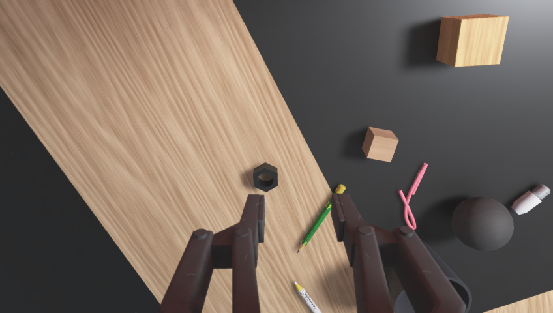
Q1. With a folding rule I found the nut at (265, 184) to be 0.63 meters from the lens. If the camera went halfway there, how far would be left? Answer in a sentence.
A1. Going by the figure you gave, it's 0.315 meters.

